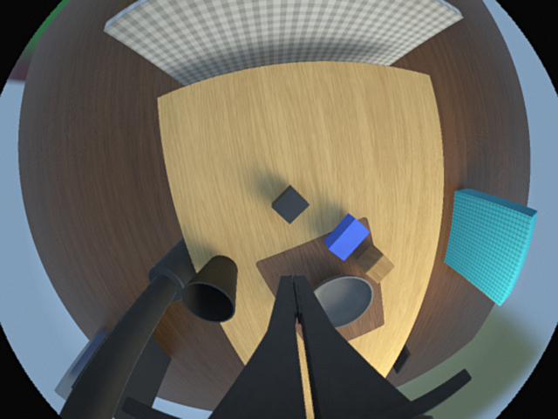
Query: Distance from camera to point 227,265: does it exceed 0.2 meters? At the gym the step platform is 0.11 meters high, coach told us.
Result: yep
